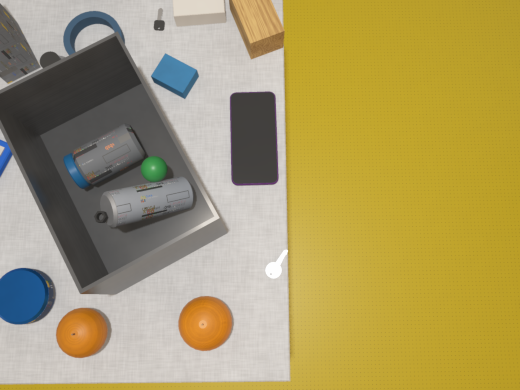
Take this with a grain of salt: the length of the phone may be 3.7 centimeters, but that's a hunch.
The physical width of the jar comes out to 6.2 centimeters.
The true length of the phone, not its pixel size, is 16 centimeters.
